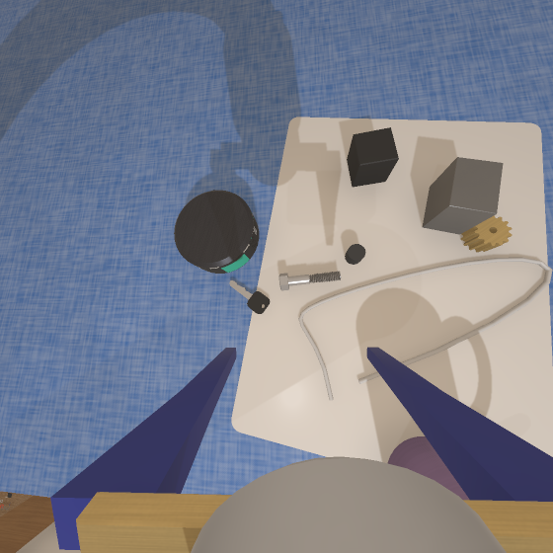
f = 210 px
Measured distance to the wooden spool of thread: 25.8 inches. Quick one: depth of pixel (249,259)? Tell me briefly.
Maybe 9.1 inches.
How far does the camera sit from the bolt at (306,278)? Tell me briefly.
The bolt at (306,278) sits about 8.3 inches away.
